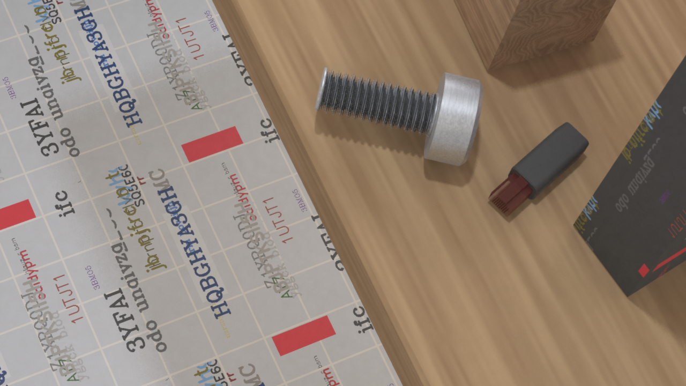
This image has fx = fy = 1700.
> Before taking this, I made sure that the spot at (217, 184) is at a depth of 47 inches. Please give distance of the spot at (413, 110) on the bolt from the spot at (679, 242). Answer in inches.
4 inches.
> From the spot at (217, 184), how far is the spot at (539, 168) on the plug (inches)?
27 inches.
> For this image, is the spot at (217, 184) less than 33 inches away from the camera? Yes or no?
No.
